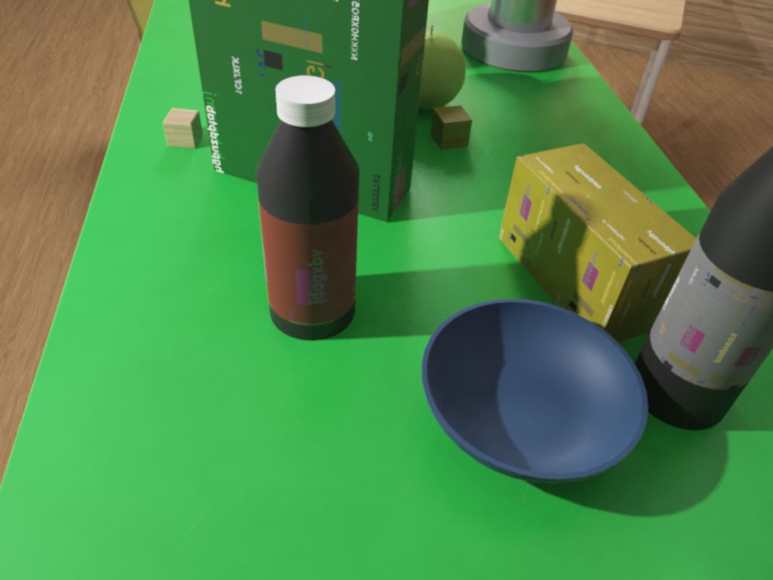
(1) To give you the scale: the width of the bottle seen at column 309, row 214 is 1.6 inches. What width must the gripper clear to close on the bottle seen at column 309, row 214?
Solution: 1.6 inches.
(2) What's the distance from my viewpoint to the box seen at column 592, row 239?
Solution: 11.6 inches.
